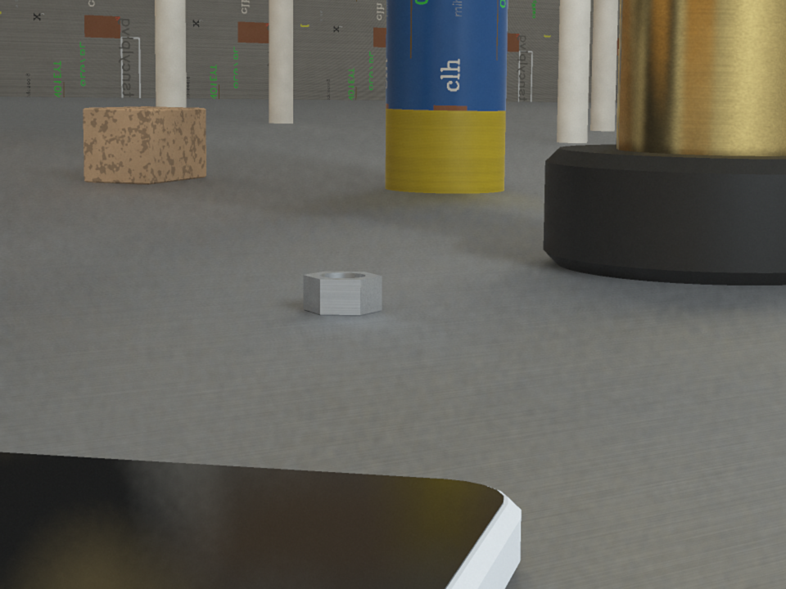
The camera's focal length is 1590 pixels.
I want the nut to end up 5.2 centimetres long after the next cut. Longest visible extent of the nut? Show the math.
Depth ≈ 37.3 cm
Endpoints: (304, 293), (381, 293)
Size in pixels = 381 - 304 = 77 px
Actual size = depth * size in pixels / focal length = 37.3 * 77 / 1590 = 1.8 cm
